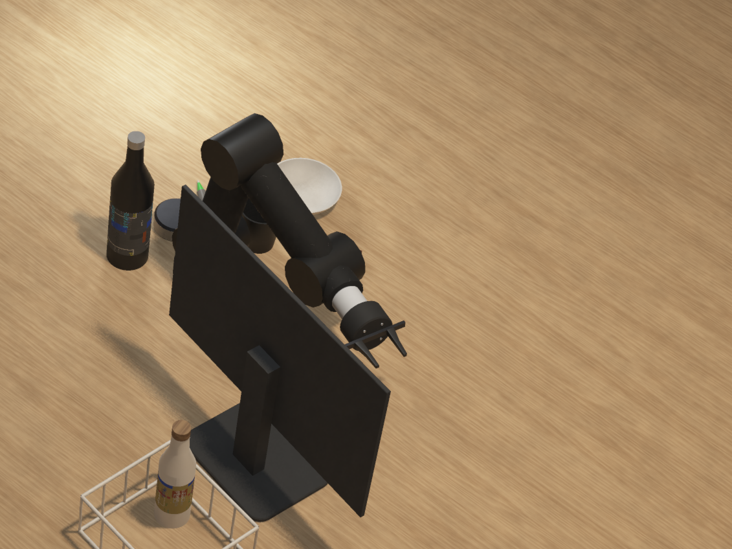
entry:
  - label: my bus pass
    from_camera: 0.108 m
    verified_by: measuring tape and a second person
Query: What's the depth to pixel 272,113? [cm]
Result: Approx. 448 centimetres.
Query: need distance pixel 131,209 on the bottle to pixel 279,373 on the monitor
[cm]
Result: Approx. 51 centimetres.
